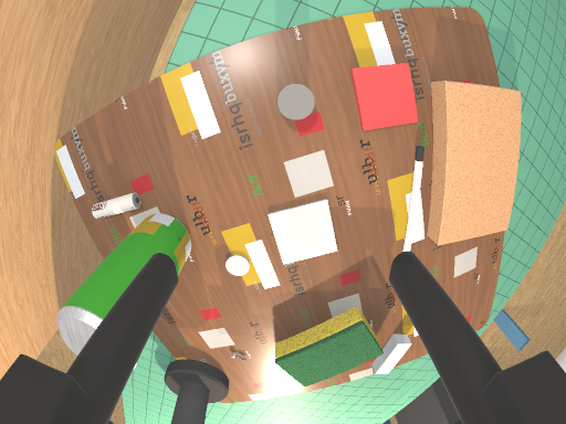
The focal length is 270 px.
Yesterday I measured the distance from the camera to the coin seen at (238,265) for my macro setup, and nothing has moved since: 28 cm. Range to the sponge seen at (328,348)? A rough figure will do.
29 cm

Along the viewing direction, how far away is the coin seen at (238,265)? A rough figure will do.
28 cm

